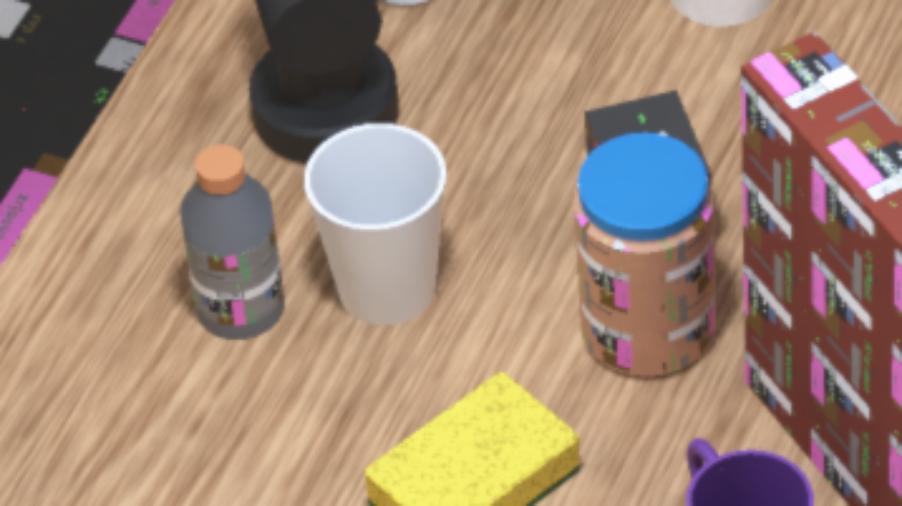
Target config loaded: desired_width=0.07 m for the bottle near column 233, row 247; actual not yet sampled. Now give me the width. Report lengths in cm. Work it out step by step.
Distance from the camera ≈ 273.4 cm
Opposite edges: (187, 248), (275, 236)
Size in pixels = sqrt((275 - 187)^2 + (248 - 236)^2) = 89 px
Focal length ≈ 4340 px
Physical size = distance from the camera * size in pixels / focal length = 273.4 * 89 / 4340 = 5.6 cm
